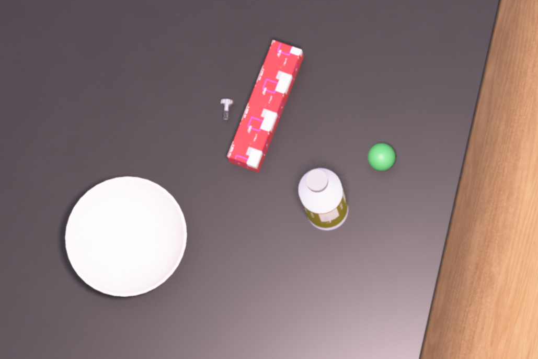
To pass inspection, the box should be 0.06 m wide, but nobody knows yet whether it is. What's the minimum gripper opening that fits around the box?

roughly 0.05 m

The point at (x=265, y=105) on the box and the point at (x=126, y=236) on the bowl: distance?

roughly 0.28 m

